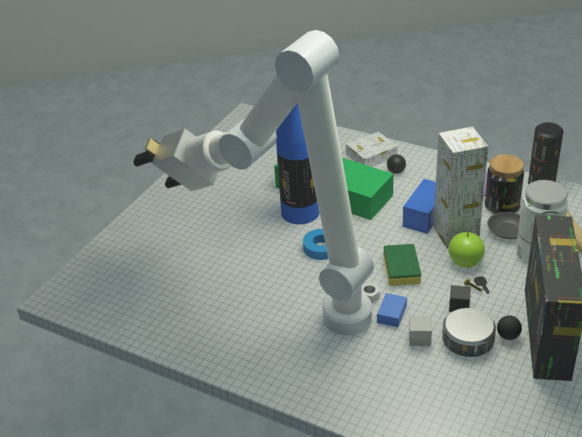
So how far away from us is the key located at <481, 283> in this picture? 1.61 m.
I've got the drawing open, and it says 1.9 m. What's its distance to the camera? 1.9 m.
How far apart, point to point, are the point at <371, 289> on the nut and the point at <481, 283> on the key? 0.23 m.
